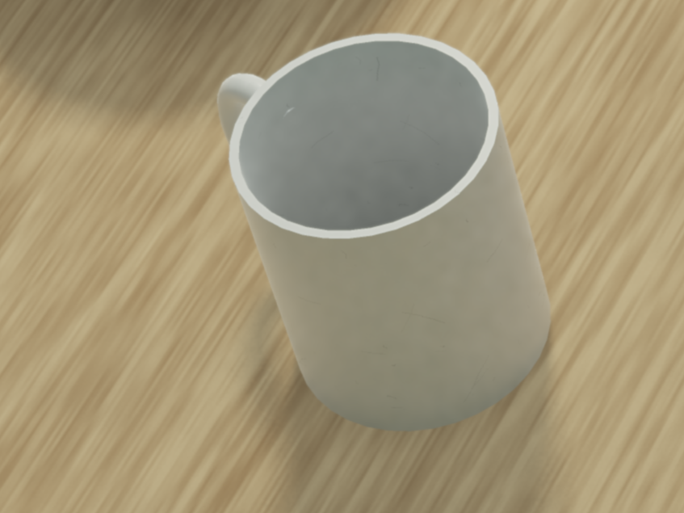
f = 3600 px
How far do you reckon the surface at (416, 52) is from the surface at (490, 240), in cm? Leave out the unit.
6.8
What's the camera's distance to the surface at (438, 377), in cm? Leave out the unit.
112.3
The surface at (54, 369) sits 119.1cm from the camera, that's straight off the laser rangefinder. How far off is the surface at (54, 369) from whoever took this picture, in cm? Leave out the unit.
119.1
